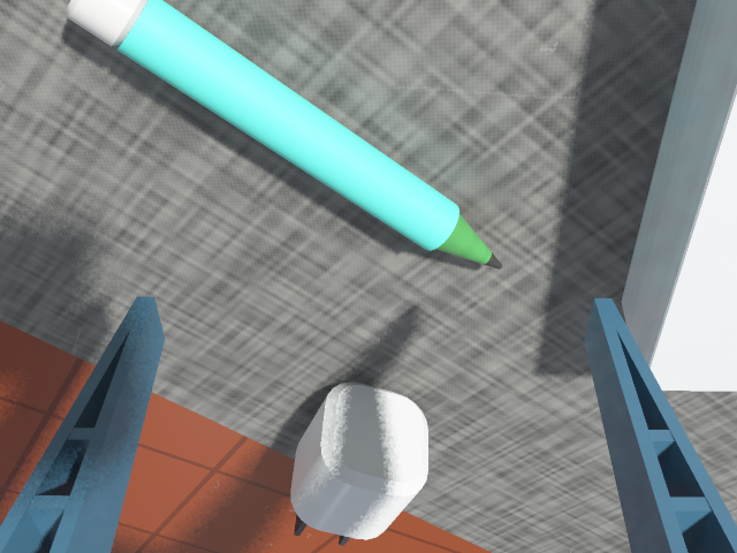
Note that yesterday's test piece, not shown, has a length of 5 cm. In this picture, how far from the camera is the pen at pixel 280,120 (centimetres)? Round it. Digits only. 14
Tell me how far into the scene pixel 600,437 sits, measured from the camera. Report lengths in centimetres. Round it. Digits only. 22
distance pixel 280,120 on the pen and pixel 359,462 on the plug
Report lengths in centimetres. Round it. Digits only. 9
